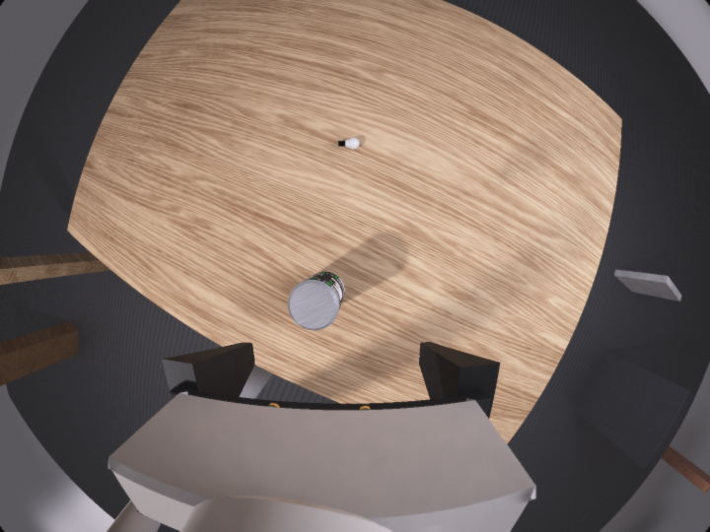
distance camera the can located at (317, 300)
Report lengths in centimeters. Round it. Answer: 33 cm
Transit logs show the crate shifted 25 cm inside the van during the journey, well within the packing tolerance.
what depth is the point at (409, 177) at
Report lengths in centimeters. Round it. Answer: 44 cm
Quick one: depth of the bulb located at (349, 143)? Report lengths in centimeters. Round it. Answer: 42 cm
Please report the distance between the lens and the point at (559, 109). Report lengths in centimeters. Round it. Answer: 42 cm
